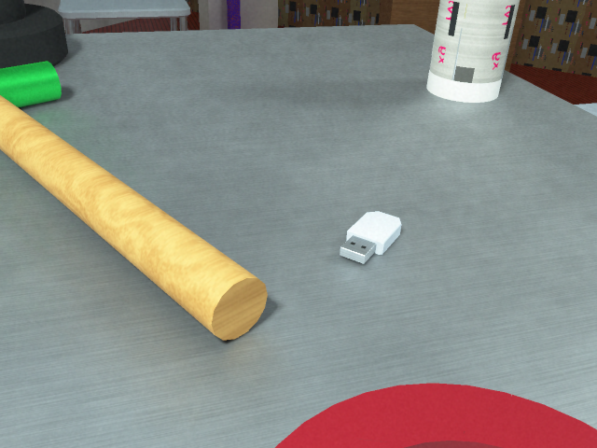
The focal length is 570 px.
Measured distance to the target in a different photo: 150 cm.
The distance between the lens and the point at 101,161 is 32.7 cm.
